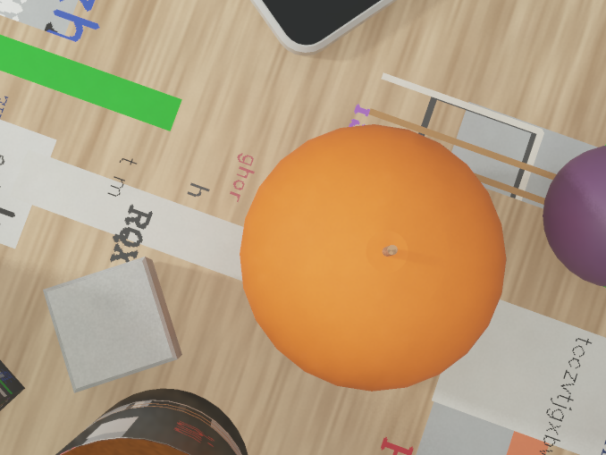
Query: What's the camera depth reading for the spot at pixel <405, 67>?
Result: 36.5 centimetres.
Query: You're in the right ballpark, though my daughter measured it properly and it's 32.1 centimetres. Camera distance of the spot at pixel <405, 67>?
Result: Depth: 32.1 centimetres.
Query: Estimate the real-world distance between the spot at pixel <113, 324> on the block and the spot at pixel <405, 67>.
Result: I get 11 centimetres.
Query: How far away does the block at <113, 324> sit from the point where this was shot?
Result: 28.5 centimetres.
